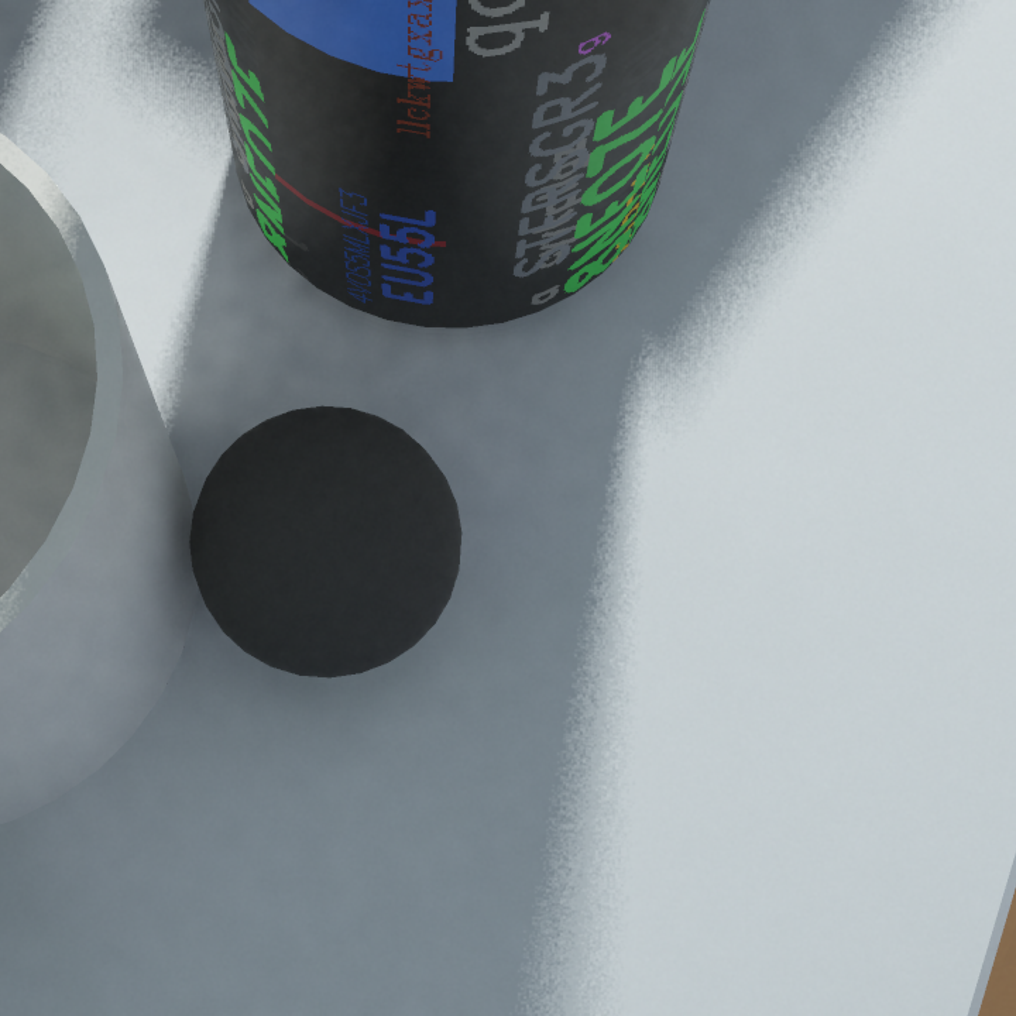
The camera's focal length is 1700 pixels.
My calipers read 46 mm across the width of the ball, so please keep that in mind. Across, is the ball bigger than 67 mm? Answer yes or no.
no

